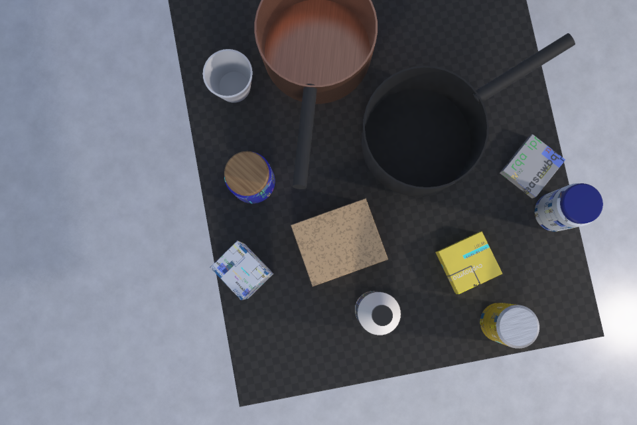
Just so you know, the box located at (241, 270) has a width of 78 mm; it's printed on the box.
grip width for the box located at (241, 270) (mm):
78
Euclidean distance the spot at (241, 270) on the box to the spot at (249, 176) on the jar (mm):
152
